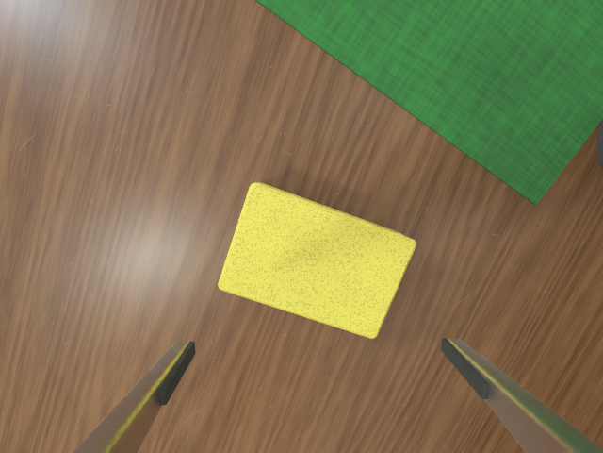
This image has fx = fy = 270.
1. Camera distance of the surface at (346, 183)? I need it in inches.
about 7.8 inches
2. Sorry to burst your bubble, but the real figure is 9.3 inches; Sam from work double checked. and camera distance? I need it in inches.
9.3 inches
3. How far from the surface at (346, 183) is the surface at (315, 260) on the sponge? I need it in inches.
about 3.1 inches
